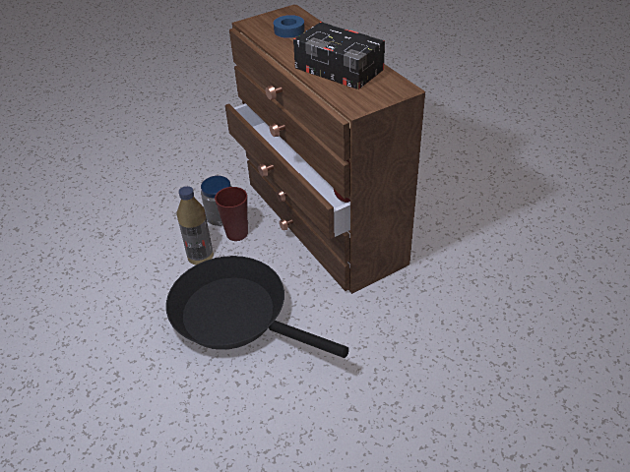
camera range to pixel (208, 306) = 134.5 cm.
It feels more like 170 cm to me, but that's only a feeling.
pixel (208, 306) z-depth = 134.5 cm.
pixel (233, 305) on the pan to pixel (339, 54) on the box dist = 55.4 cm.
